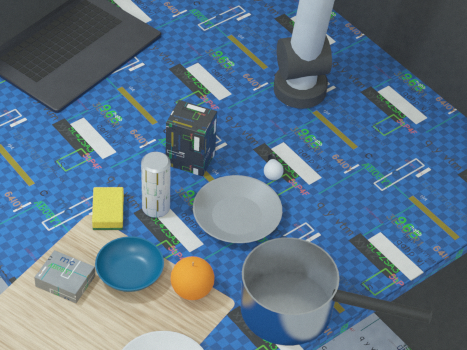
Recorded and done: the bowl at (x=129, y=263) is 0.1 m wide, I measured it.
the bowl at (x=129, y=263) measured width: 0.1 m.
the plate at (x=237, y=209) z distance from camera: 1.86 m.
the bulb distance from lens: 1.88 m.
